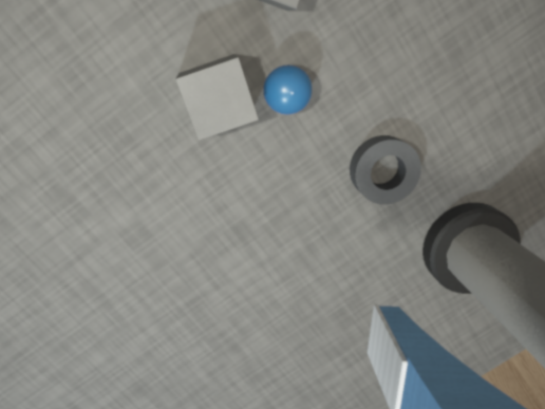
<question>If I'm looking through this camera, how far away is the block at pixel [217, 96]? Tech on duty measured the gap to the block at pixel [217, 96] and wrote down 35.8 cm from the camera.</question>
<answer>35.8 cm</answer>
